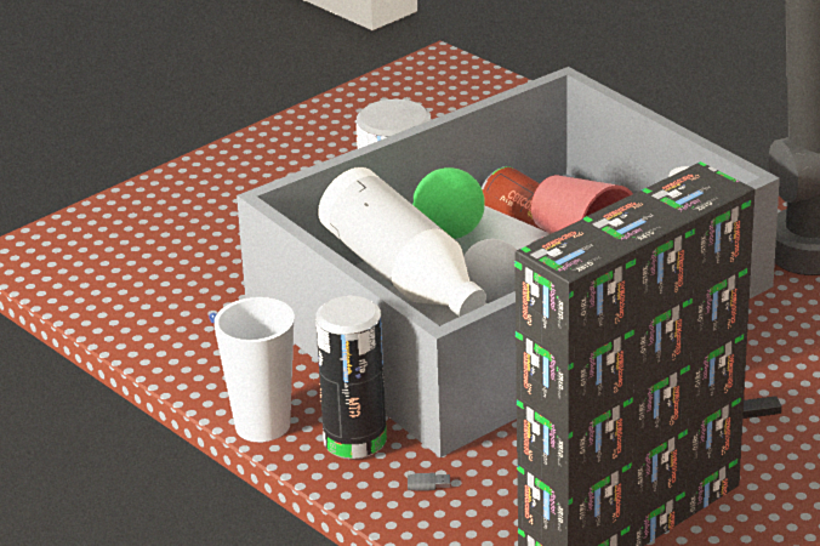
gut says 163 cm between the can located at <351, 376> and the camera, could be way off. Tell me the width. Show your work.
Depth: about 163.2 cm
Edges: (320, 379), (382, 375)
Span in pixels = sqrt((382 - 320)^2 + (379 - 375)^2) = 62 px
Focal length: about 1990 px
Real span = depth * span in pixels / focal length = 163.2 * 62 / 1990 = 5.1 cm
